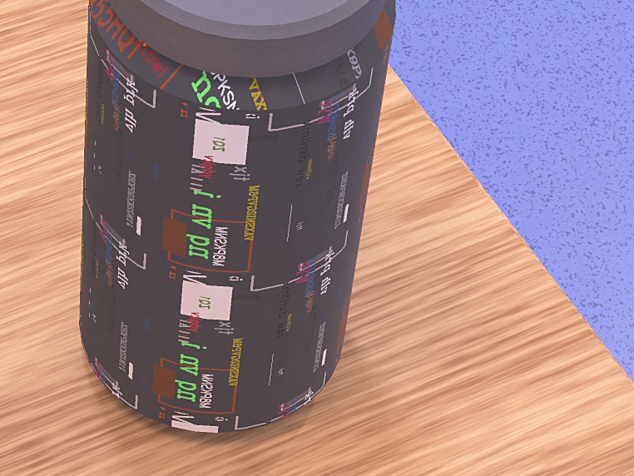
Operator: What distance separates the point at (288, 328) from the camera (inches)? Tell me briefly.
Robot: I'd say 23 inches.
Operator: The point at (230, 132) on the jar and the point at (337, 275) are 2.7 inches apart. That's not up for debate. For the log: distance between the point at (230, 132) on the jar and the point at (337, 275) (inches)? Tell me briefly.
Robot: Straight line: 2.7 inches.
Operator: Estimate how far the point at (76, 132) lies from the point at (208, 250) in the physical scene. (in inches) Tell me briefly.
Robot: 5 inches
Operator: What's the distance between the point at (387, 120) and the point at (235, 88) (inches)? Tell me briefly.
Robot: It comes to 6.6 inches.
